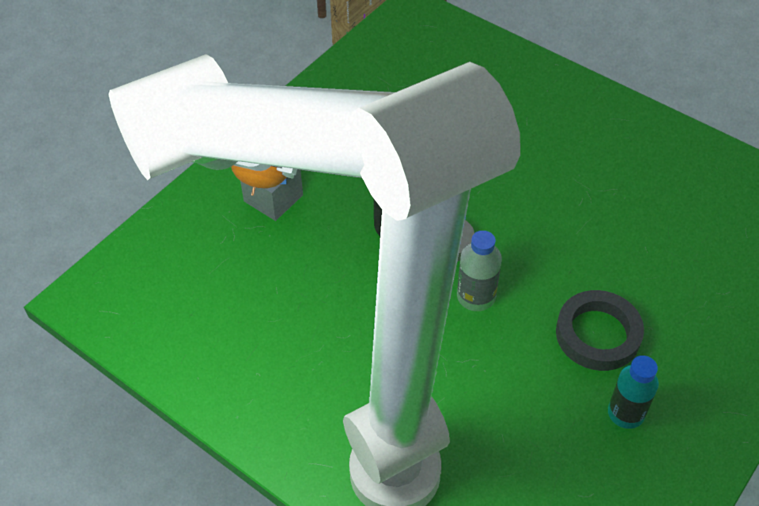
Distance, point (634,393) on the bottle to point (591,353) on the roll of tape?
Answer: 11.1 cm
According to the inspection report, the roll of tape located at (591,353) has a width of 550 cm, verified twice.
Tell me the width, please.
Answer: About 11.1 cm, going by the photo. Is 550 cm a typo?
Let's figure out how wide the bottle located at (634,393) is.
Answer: 4.5 cm
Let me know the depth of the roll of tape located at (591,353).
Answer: 129.2 cm
